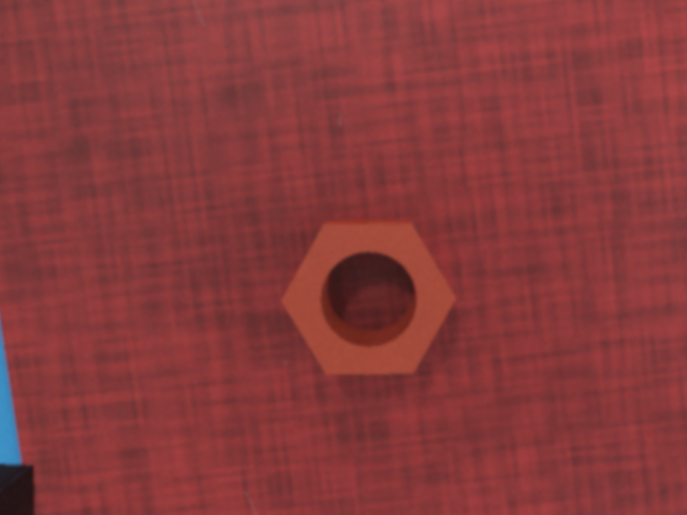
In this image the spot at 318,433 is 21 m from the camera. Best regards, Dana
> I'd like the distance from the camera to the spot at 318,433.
It looks closer to 21 centimeters, so I'd double-check that 21 m.
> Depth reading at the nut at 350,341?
About 18.8 centimeters from the camera.
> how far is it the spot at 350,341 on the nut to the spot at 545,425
My estimate is 6.4 centimeters.
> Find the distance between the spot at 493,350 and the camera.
20.4 centimeters from the camera.
